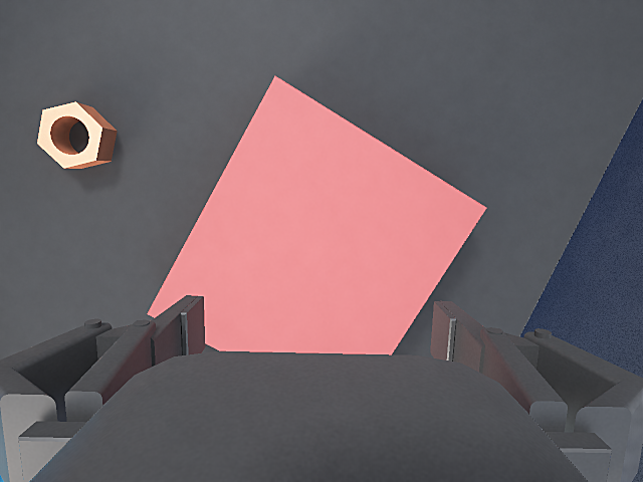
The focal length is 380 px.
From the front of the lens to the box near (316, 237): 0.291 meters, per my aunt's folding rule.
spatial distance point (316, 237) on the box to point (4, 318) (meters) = 0.299
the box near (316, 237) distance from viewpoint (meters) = 0.291
